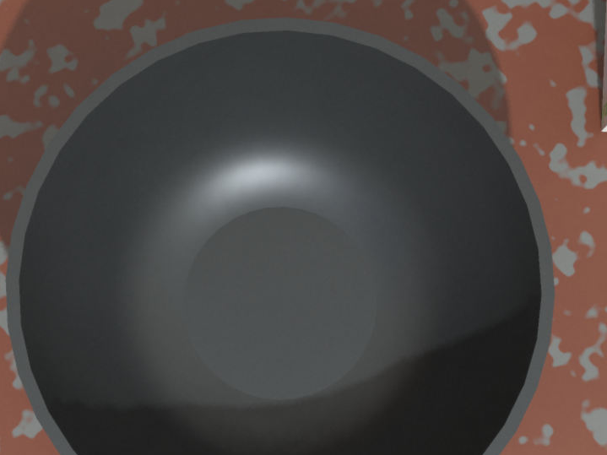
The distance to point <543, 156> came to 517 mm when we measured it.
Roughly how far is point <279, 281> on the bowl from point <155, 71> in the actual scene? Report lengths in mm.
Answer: 67
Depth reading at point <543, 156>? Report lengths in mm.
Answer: 517
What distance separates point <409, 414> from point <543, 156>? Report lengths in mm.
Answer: 75
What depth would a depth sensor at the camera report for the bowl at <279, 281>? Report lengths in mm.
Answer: 509
